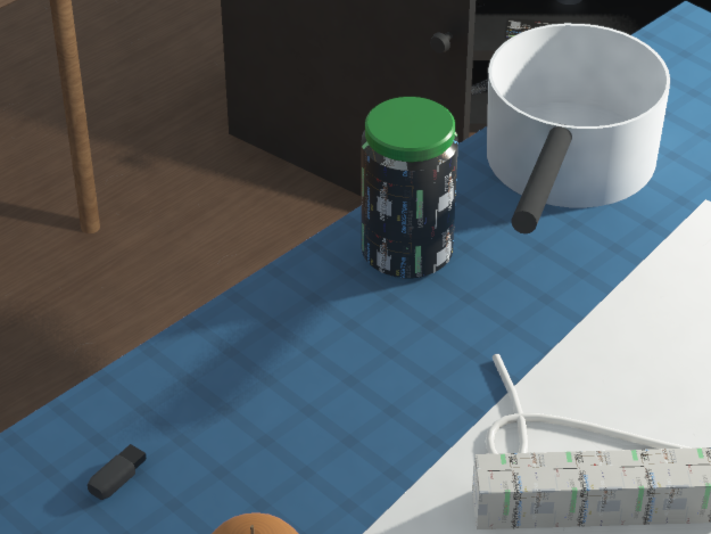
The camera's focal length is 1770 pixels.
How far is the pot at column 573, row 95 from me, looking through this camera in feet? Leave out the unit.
5.9
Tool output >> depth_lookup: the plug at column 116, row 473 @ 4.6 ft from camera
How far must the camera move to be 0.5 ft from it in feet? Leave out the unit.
4.1
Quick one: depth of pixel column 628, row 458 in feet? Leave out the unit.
4.5
